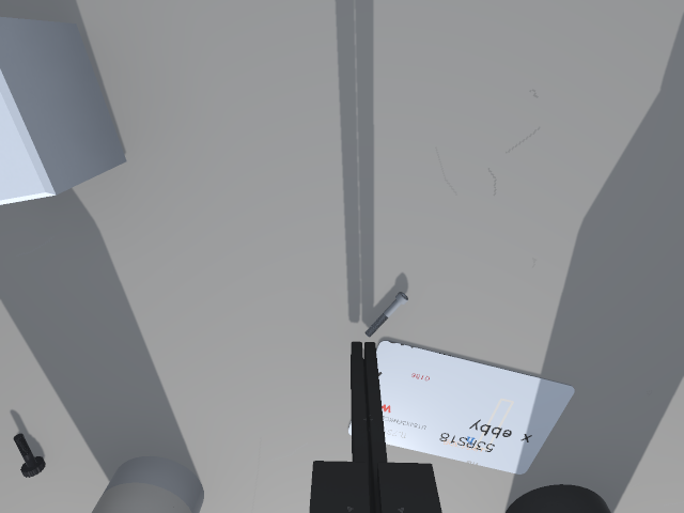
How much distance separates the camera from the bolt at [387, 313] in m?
0.18
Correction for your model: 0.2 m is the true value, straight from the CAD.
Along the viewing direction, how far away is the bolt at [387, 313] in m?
0.2
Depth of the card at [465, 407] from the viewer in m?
0.223
